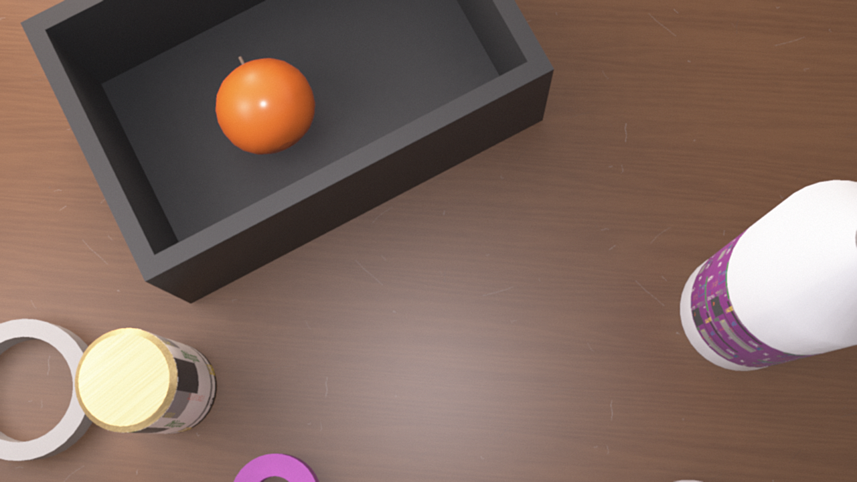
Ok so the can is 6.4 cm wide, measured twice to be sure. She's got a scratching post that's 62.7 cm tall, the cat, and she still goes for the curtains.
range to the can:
71.2 cm
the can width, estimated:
6.4 cm
